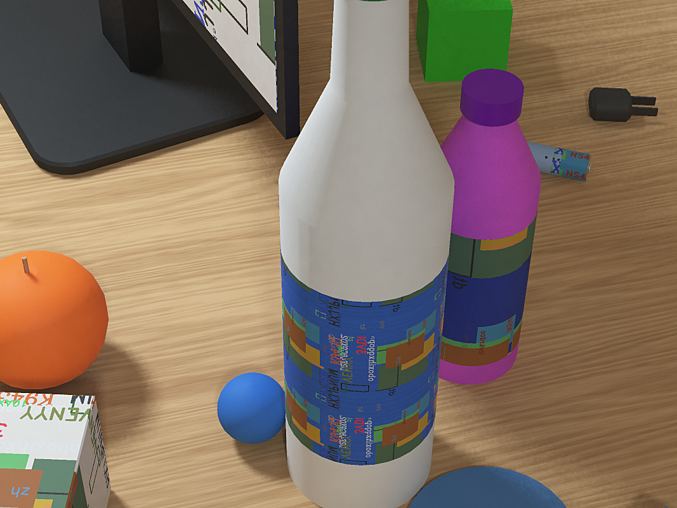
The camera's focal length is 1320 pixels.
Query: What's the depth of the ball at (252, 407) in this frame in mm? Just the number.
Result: 677
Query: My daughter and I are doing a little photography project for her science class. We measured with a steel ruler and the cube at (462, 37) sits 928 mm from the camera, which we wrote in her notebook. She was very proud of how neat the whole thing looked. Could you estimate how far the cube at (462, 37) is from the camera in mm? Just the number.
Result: 928
